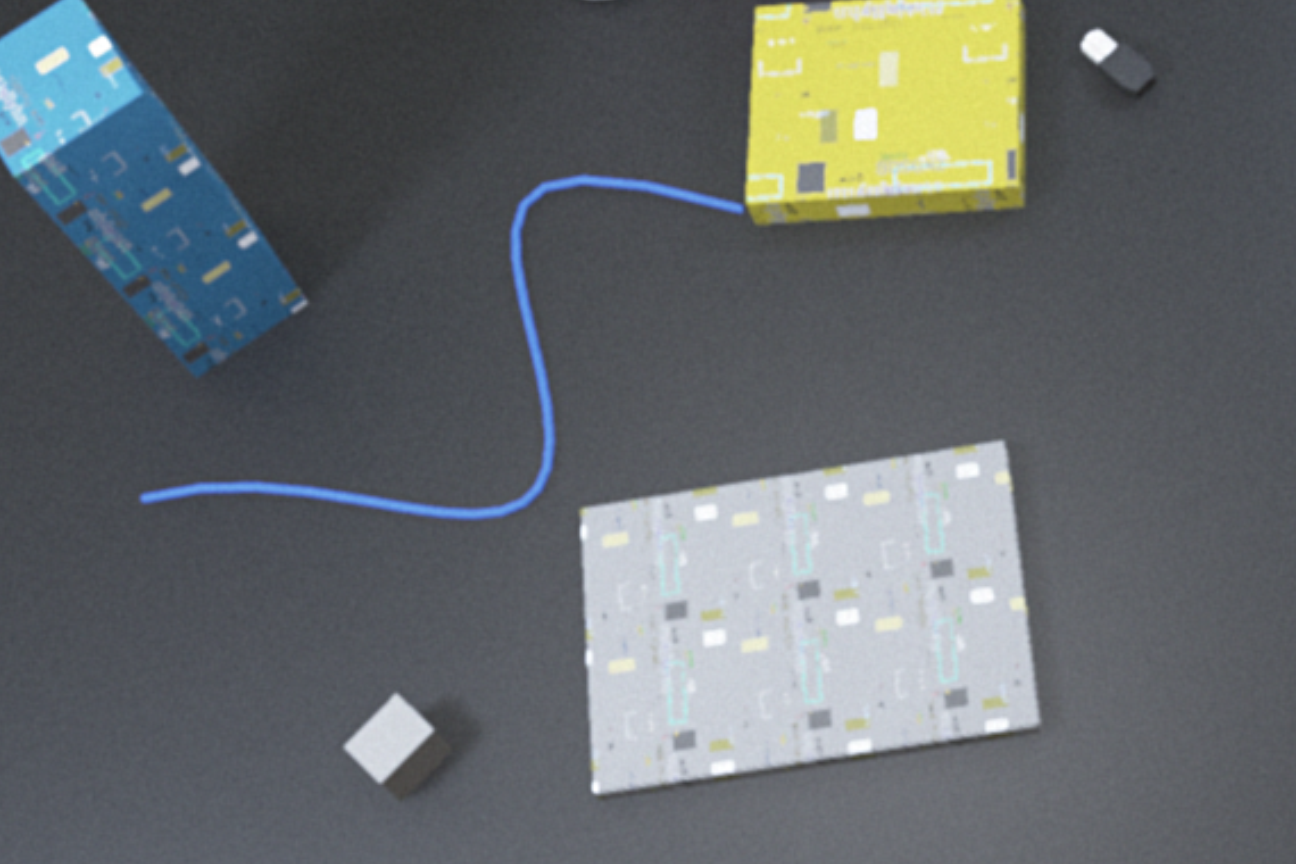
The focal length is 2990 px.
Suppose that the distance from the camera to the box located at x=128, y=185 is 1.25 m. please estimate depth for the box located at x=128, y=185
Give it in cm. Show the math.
Depth = 125.0 cm (as stated)
There's nothing to calculate: the depth is 125.0 cm.
